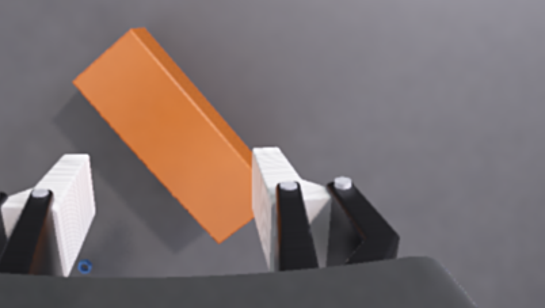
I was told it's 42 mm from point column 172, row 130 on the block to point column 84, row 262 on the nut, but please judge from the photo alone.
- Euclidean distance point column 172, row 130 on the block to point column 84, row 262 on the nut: 149 mm
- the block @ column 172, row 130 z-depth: 256 mm
